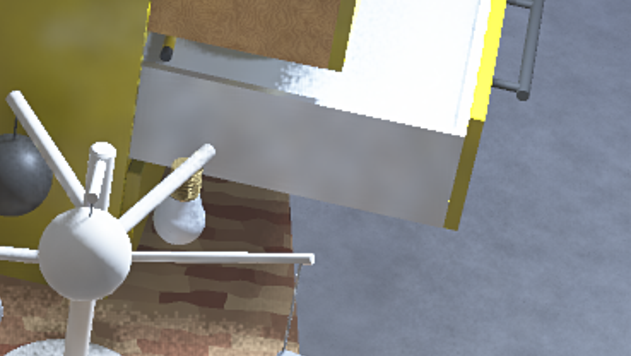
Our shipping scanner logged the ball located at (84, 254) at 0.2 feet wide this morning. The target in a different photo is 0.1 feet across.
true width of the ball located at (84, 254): 0.2 feet
